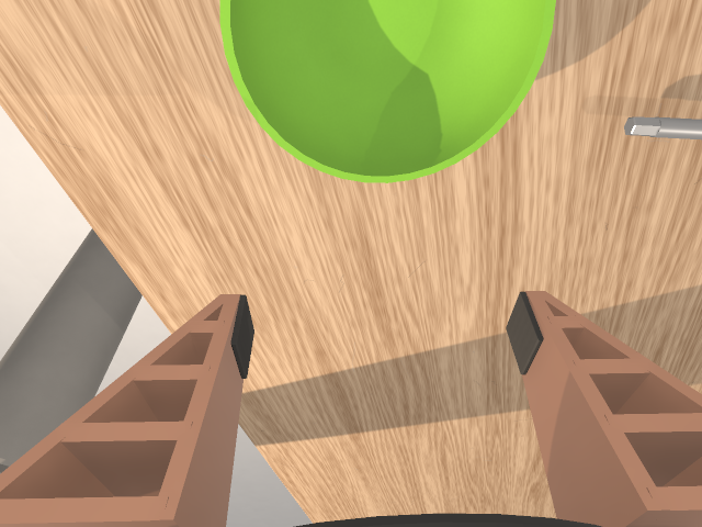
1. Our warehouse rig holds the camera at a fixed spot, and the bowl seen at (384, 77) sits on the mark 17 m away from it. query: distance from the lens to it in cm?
It looks closer to 17.4 centimetres, so I'd double-check that 17 m.
